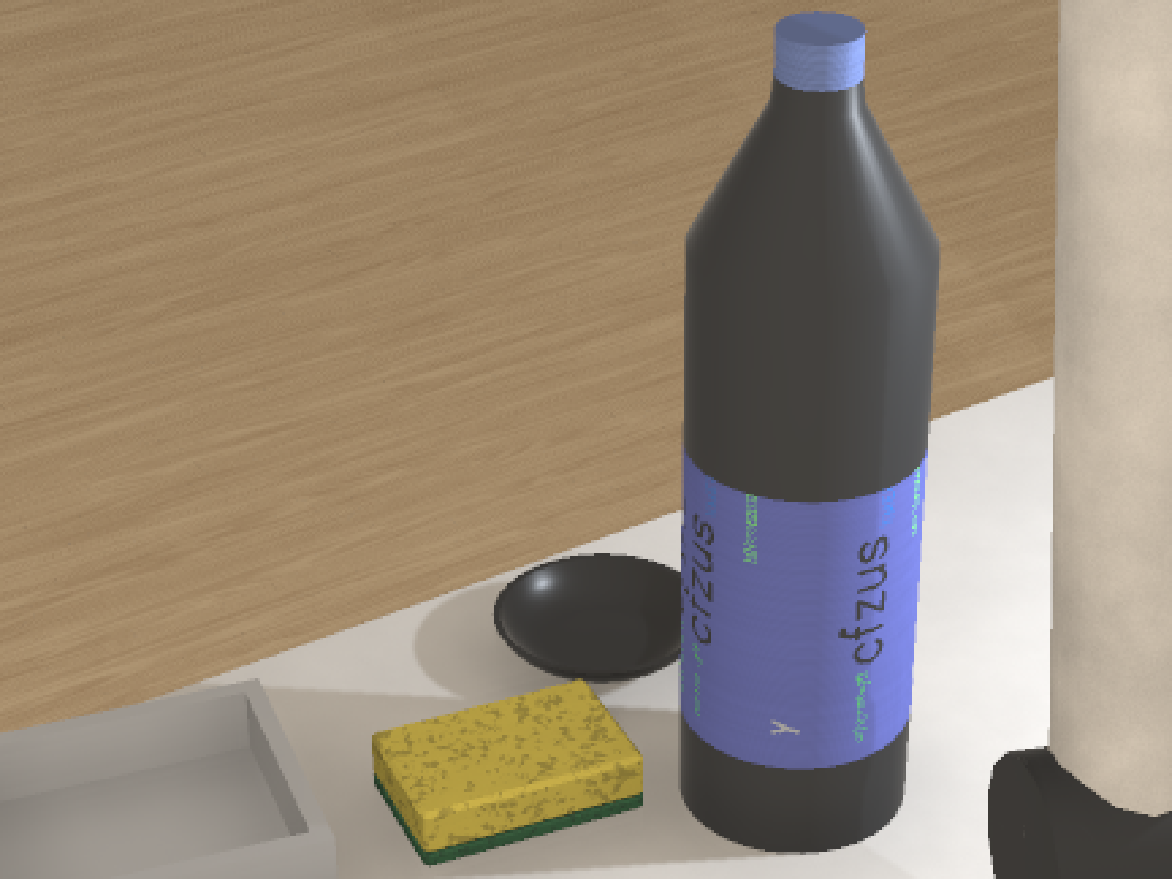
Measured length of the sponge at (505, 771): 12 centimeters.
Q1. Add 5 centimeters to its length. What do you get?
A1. It works out to 17 centimeters.

